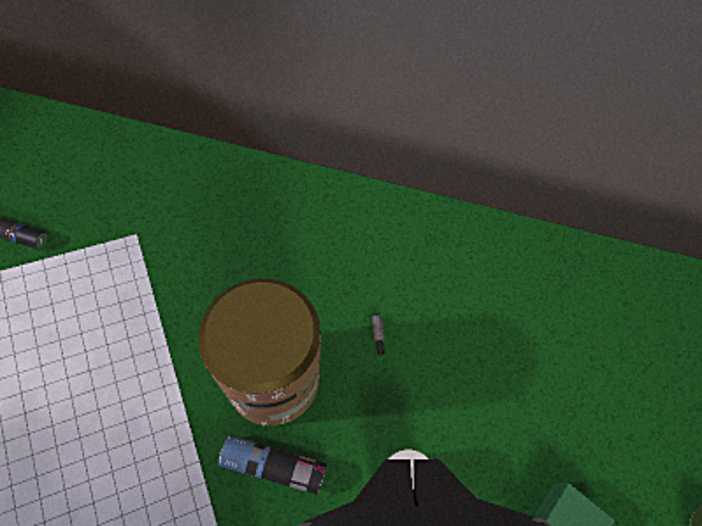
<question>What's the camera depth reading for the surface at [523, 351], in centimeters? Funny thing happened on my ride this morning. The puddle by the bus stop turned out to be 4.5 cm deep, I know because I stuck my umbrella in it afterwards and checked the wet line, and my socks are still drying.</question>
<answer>44.2 cm, roughly.</answer>
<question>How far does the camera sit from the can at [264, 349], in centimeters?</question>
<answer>30.7 cm.</answer>
